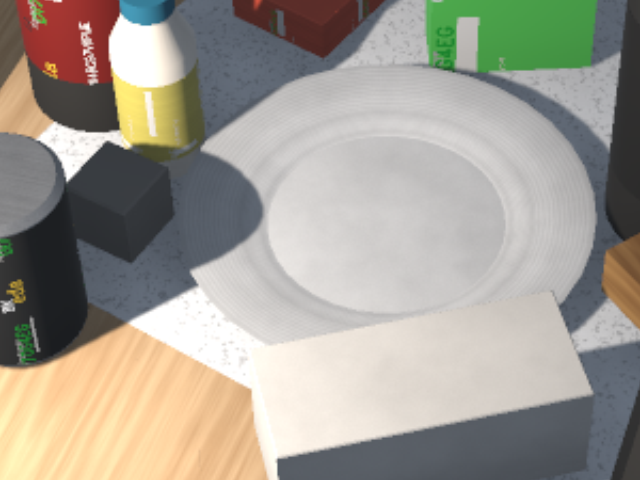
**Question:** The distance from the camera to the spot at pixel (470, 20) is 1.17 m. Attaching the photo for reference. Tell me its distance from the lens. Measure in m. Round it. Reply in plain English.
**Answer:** The z-distance from the camera to the spot at pixel (470, 20) is 1.17 m.

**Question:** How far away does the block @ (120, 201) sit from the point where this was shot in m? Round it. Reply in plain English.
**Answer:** The camera sees the block @ (120, 201) at a depth of 1.08 m.

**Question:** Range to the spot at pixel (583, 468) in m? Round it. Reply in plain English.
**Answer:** Seen from the camera, the spot at pixel (583, 468) lies at a depth of 1 m.

